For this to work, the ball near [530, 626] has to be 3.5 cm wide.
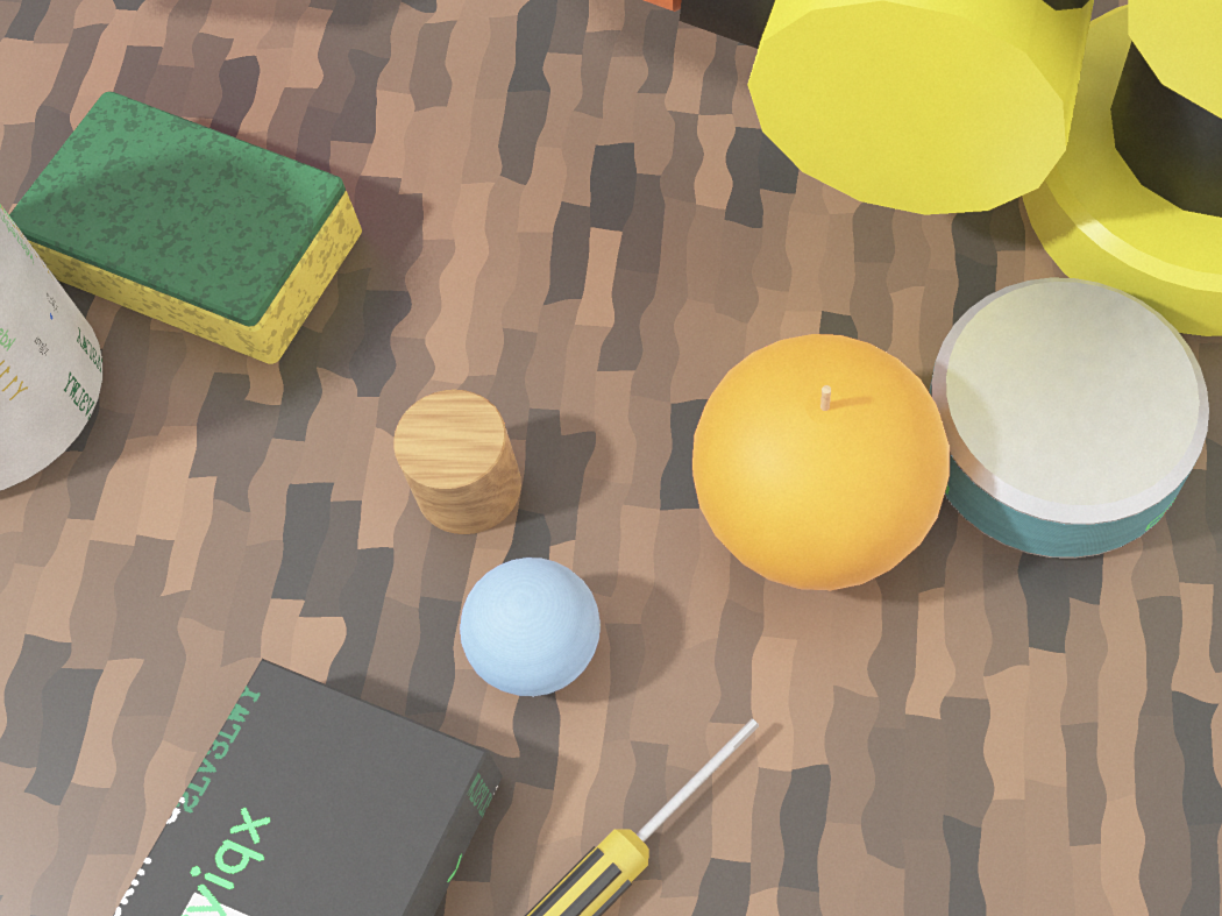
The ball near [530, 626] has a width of 3.9 cm.
